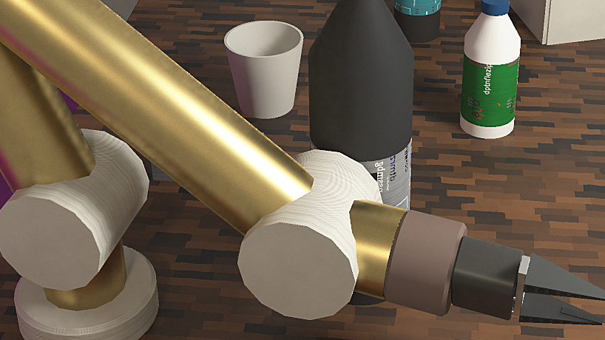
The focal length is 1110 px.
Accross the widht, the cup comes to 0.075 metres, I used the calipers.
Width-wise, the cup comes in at 0.075 metres.
